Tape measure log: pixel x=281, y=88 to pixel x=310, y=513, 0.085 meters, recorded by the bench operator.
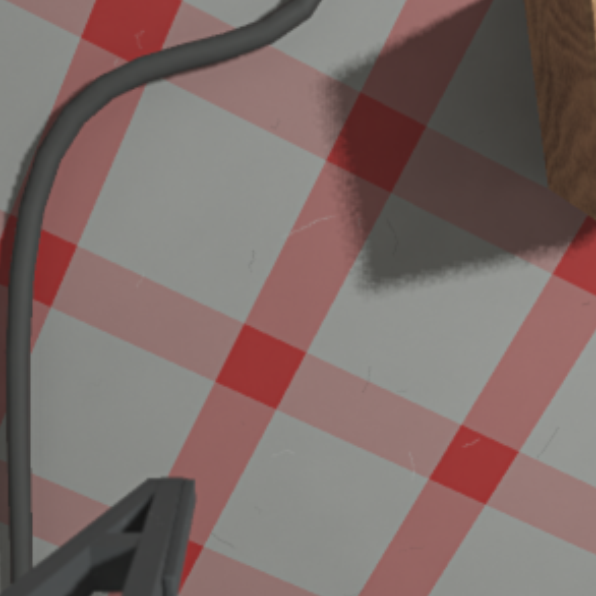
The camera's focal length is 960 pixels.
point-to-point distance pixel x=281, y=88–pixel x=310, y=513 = 0.085 meters
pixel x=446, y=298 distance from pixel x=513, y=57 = 0.045 meters
